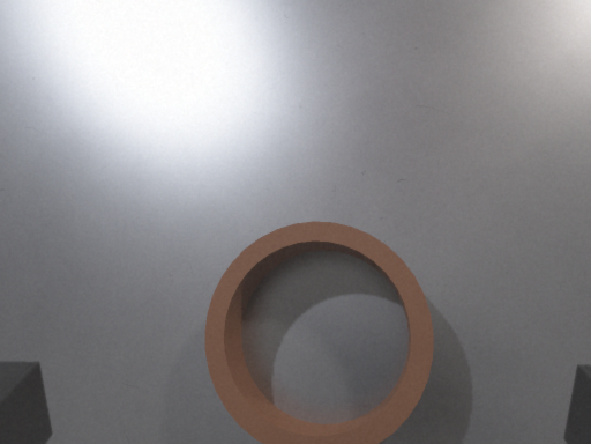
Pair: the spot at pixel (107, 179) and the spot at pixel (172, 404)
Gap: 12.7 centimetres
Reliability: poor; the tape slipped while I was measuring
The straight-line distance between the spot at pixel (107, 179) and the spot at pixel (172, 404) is 12 centimetres.
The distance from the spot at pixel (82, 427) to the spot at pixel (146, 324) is 5.6 centimetres.
